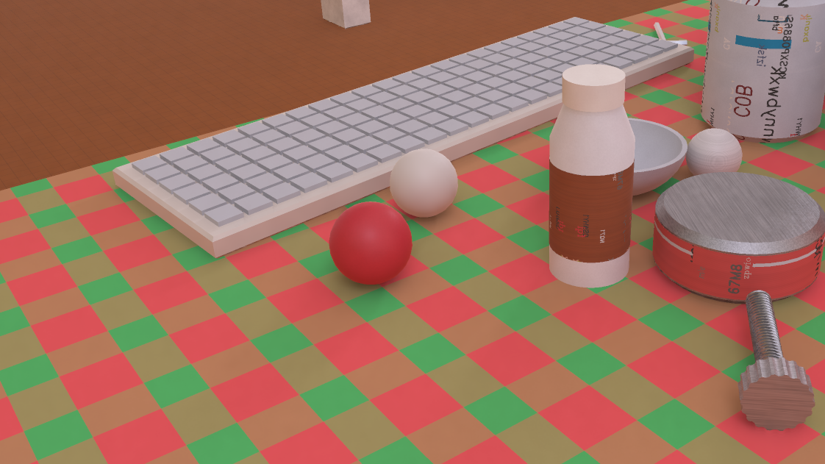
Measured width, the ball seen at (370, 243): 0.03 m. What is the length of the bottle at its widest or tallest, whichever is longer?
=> 0.082 m.
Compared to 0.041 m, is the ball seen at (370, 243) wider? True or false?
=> False.
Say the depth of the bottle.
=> 0.332 m.
